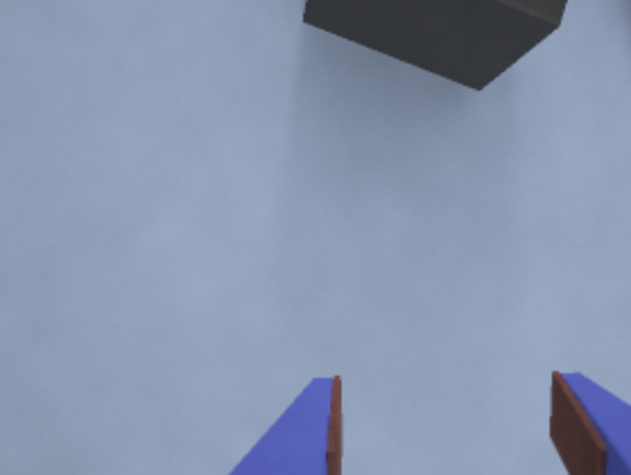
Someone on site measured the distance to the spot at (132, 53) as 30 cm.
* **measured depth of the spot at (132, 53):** 30 cm.
